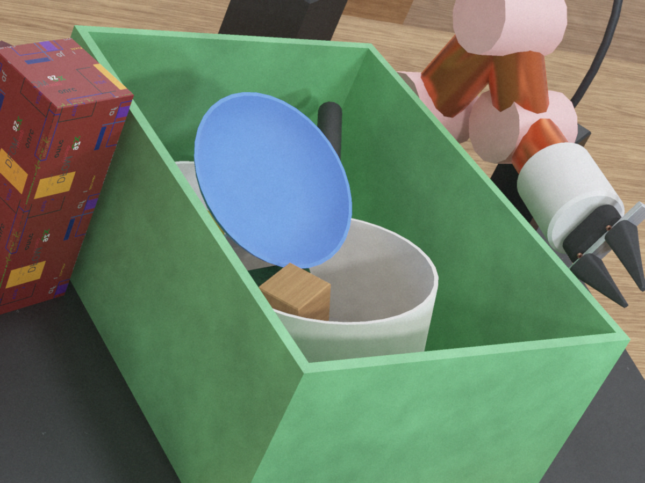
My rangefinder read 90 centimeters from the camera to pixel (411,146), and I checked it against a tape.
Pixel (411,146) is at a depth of 90 centimeters.
